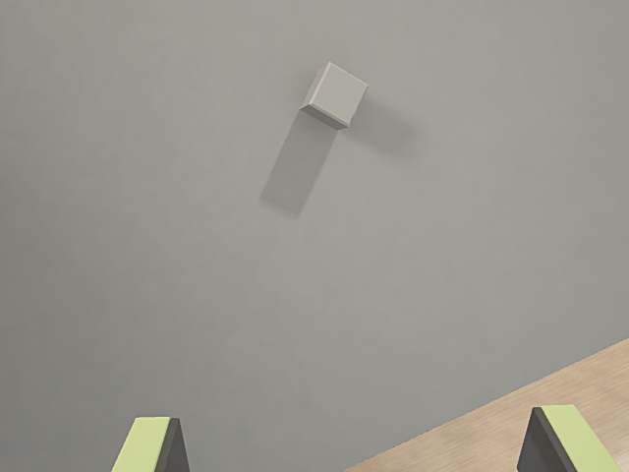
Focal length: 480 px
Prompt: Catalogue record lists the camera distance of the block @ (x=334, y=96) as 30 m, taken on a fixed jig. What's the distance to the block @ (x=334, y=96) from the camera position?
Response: That 30 m doesn't fit this picture. I'd estimate 30.3 cm.

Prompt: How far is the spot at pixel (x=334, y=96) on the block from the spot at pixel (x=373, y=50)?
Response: 6 cm or so.

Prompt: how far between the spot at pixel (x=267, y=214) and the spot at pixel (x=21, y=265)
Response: ~15.7 cm

